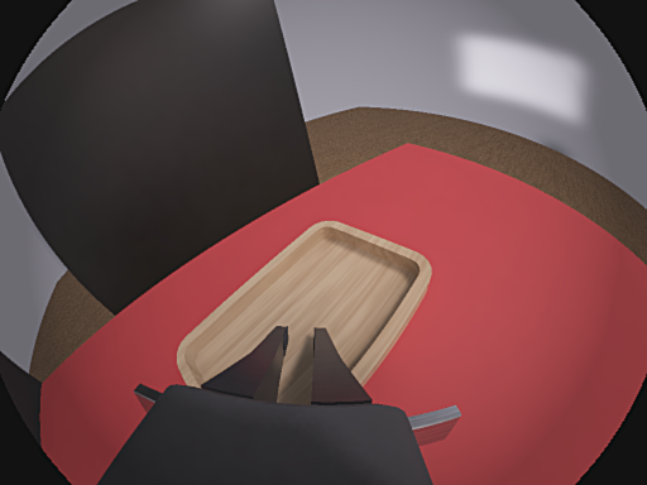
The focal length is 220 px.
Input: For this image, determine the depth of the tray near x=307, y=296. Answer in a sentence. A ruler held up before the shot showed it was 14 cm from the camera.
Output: The camera is separated from the tray near x=307, y=296 by 14 cm.
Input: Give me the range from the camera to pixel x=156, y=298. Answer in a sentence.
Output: The range from the camera to pixel x=156, y=298 is 16.7 cm.
